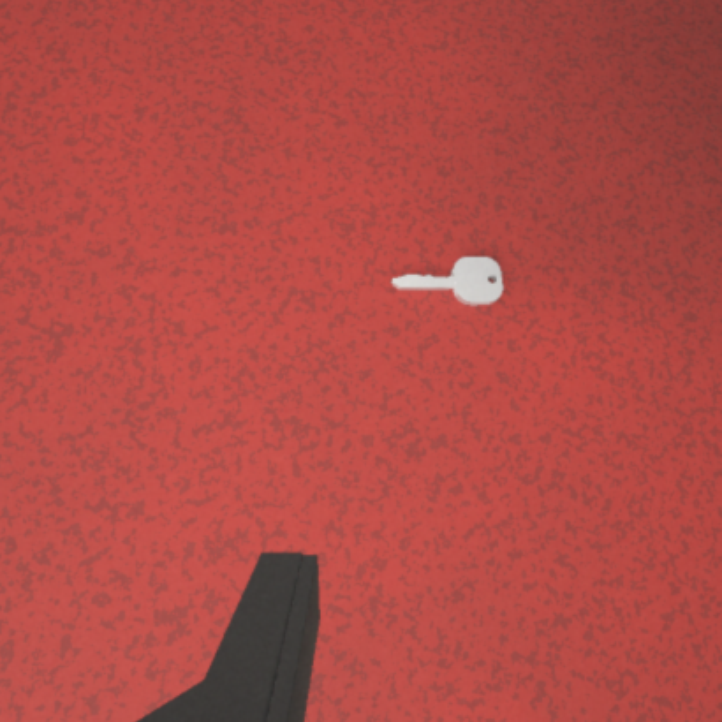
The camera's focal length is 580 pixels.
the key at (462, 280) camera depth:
9 inches
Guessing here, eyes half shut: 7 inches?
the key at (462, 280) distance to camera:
9 inches
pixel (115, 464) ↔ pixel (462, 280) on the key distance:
6 inches
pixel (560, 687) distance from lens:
8 inches
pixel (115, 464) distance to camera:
8 inches
